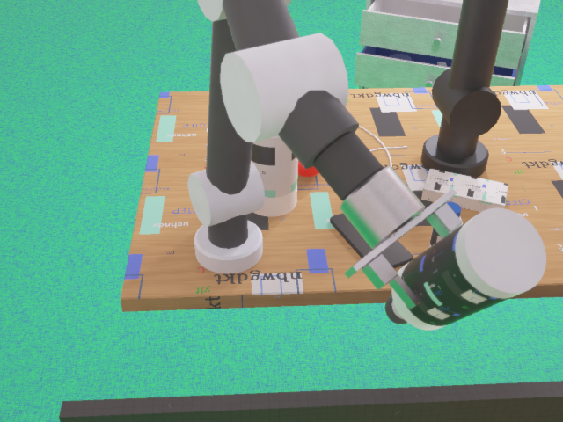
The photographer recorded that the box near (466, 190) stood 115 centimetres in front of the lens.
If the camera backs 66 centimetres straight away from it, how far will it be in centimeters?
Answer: 181 centimetres
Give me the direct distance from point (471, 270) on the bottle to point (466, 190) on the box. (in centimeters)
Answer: about 71 centimetres
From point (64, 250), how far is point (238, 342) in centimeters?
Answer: about 77 centimetres
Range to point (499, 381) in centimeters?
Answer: about 192 centimetres
